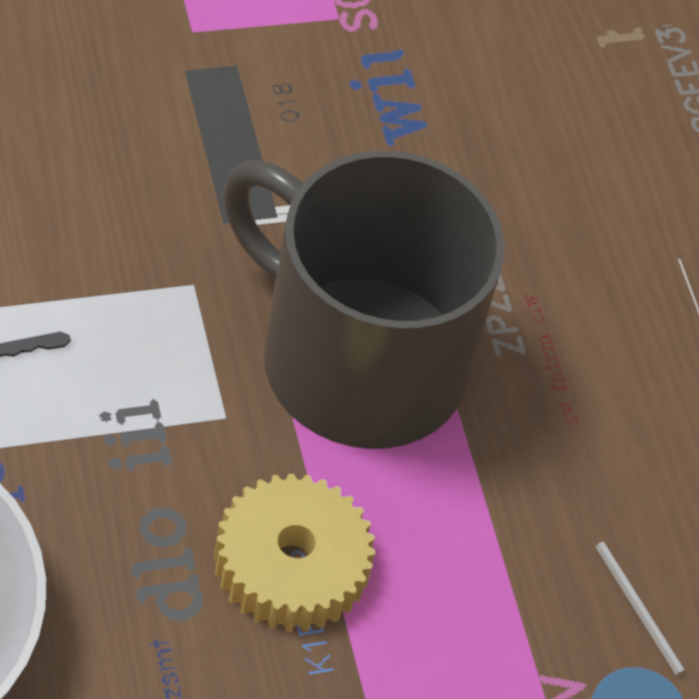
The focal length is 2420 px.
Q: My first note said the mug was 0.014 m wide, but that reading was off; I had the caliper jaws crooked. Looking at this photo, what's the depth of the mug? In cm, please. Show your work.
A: Actual size ≈ 8.8 cm
Endpoints: (271, 308), (494, 291)
Size in the image = sqrt((494 - 271)^2 + (308 - 291)^2) = 224 px
Distance = focal length * actual size / size in the image = 2420 * 8.8 / 224 = 95.1 cm
